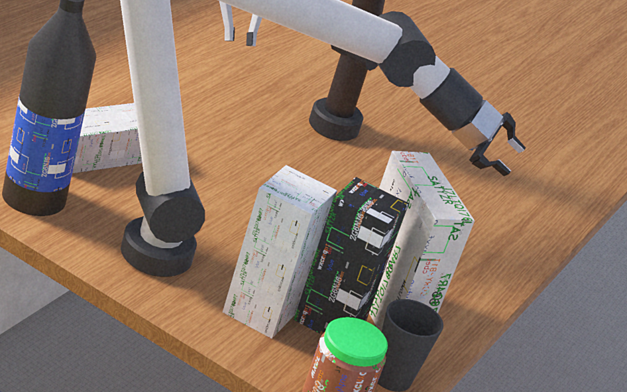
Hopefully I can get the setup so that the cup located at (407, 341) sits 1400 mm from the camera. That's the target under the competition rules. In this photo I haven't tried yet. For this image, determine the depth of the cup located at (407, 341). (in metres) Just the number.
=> 1.79
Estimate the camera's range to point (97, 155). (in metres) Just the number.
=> 2.07
